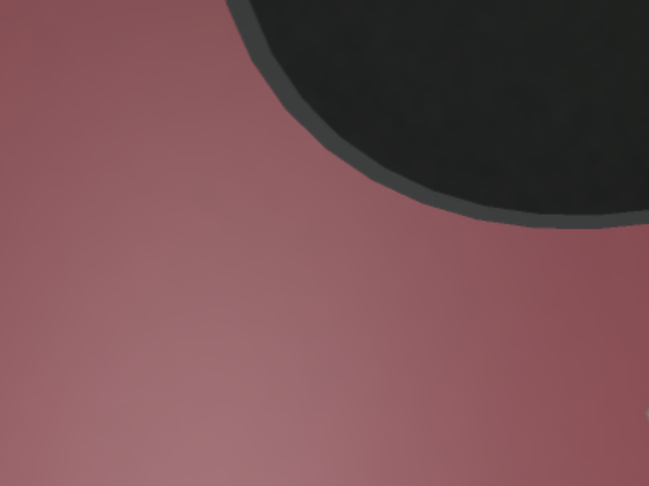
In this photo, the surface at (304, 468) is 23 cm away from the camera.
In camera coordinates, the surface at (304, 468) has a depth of 23 cm.
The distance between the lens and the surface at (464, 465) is 23 cm.
